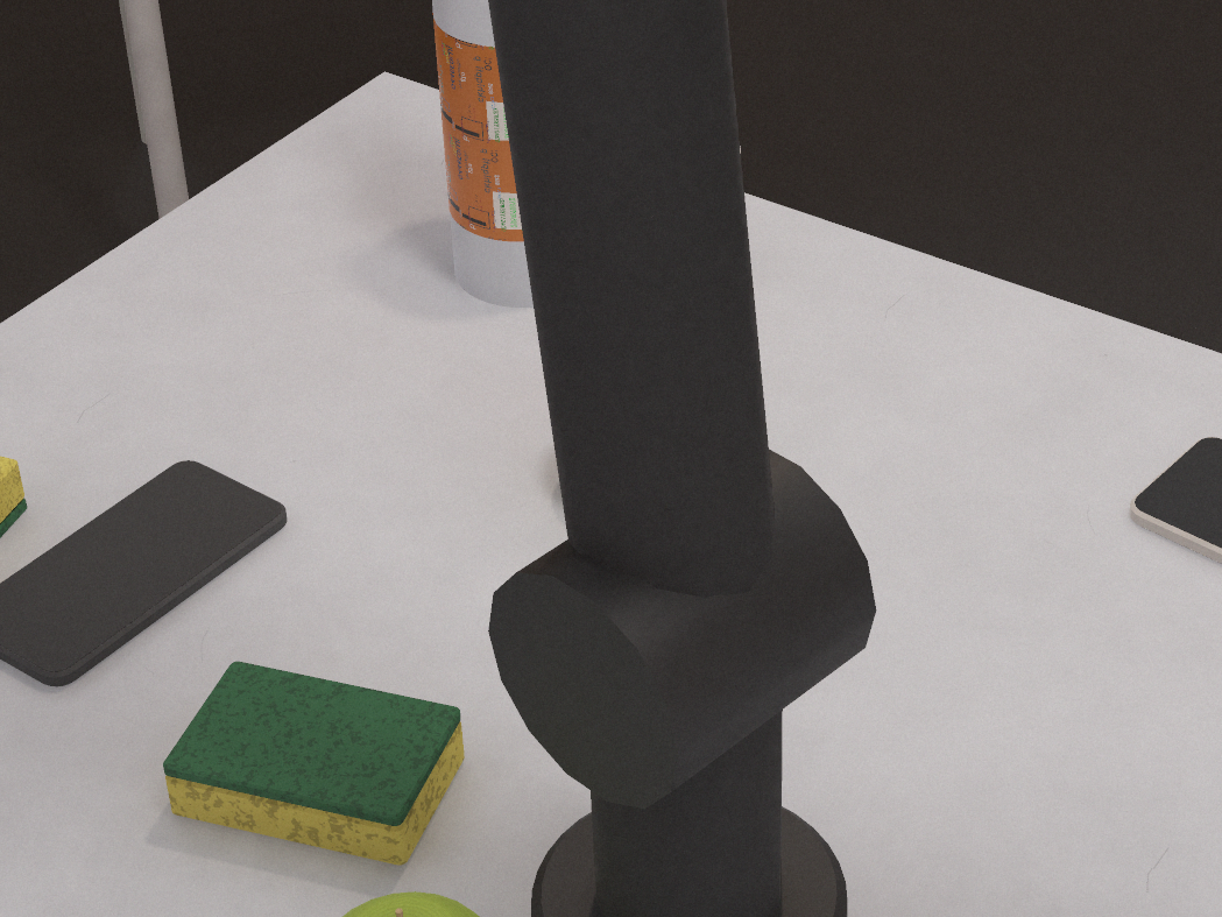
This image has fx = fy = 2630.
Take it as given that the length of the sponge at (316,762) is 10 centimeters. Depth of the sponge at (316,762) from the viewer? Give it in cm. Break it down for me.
Real span ≈ 10.0 cm (as stated)
Edge pixels: (184, 732), (445, 790)
Span in pixels = √((445 − 184)² + (790 − 732)²) = 267 px
Distance = focal length × real span ÷ span in pixels = 2630 × 10.0 ÷ 267 = 98.5 cm
